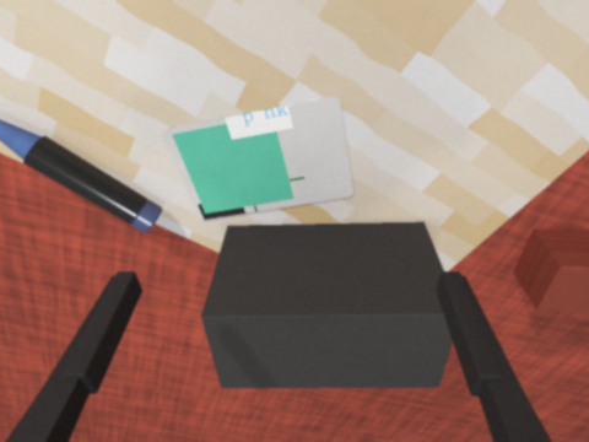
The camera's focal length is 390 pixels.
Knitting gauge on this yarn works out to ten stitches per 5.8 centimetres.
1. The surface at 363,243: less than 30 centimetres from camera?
Yes
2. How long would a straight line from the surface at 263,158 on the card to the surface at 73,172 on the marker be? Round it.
9 centimetres
